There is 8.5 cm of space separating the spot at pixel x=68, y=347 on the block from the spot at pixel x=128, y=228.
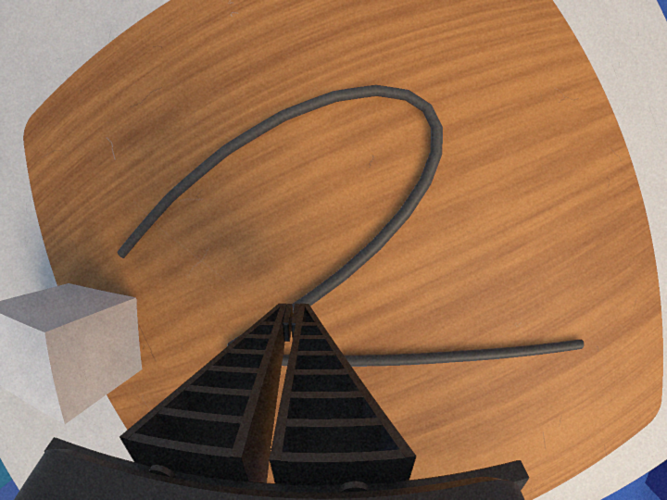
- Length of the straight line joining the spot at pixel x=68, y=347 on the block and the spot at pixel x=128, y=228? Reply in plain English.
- It comes to 8.5 cm.
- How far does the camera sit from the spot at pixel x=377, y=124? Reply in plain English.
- It's 16.6 cm away.
